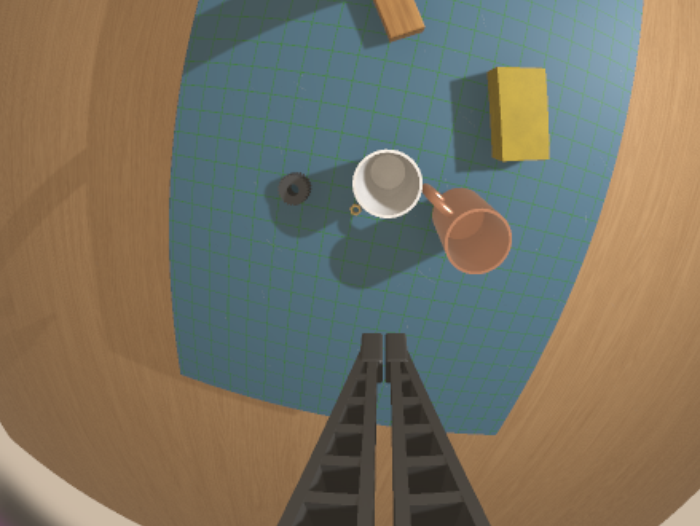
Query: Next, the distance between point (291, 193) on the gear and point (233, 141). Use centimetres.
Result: About 10.6 centimetres apart.
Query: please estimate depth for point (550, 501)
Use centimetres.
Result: Somewhere near 183 centimetres.
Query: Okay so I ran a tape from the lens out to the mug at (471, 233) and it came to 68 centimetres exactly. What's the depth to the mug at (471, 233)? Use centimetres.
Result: 68 centimetres from the camera.
